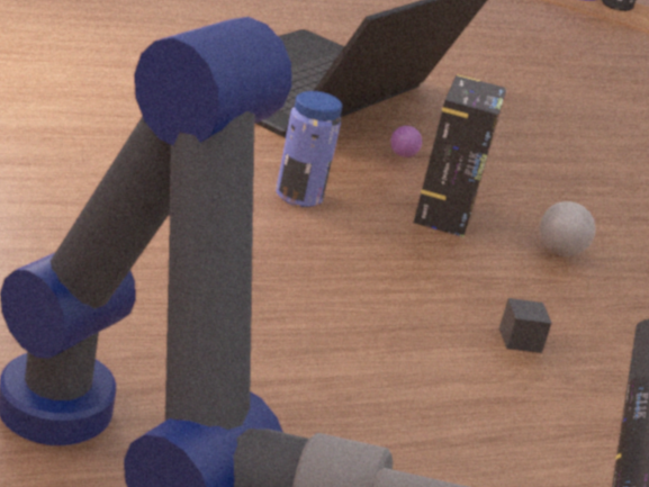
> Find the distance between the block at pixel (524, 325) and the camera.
1317 mm.
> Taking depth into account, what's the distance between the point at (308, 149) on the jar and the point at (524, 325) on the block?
340 mm.
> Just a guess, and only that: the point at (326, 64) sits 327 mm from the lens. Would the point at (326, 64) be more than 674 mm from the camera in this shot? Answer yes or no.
Yes.
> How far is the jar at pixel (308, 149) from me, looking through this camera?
1472 mm.
